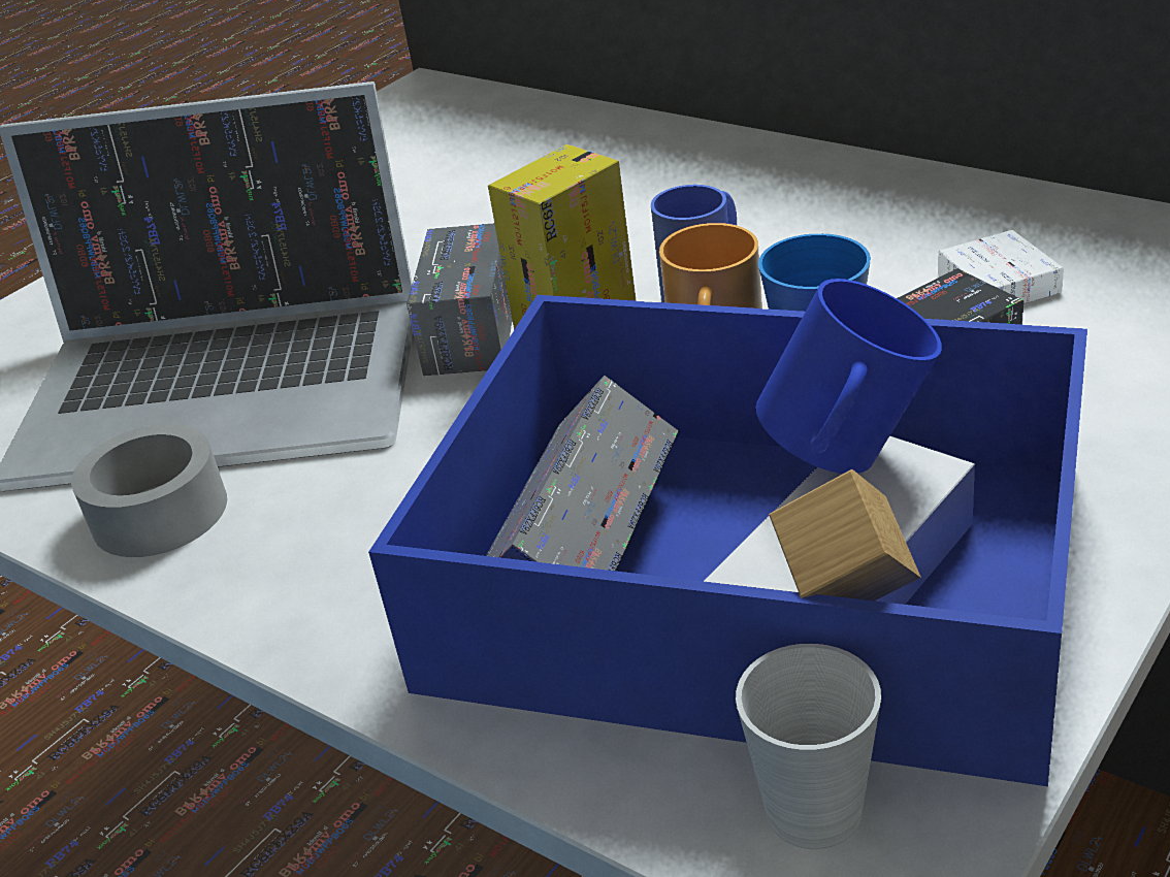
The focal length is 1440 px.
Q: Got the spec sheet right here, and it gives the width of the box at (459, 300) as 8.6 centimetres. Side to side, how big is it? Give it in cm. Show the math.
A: Real span = 8.6 cm, as given
Answer: 8.6 cm
